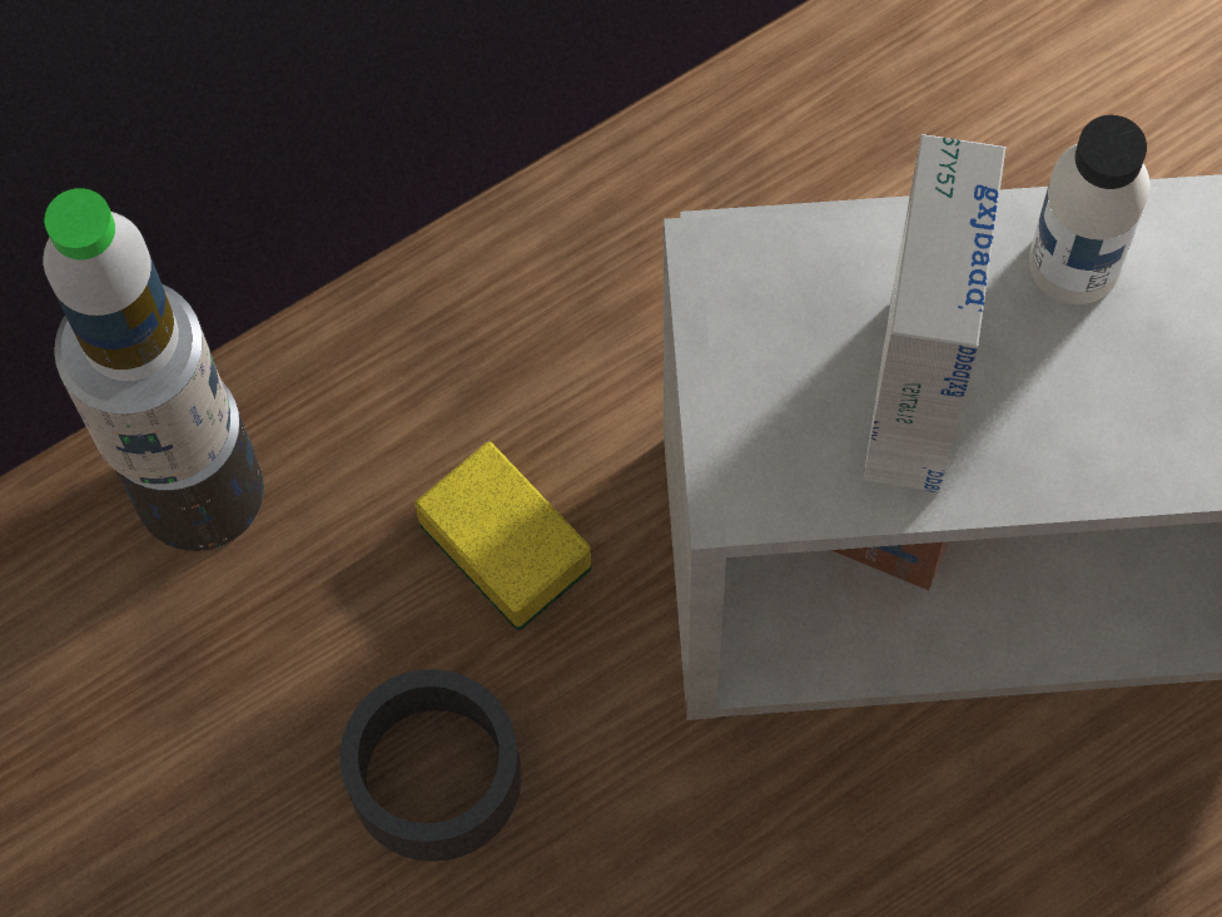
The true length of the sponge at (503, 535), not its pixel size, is 9.3 centimetres.
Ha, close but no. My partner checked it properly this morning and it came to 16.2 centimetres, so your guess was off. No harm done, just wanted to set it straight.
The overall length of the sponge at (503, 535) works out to 16.2 centimetres.
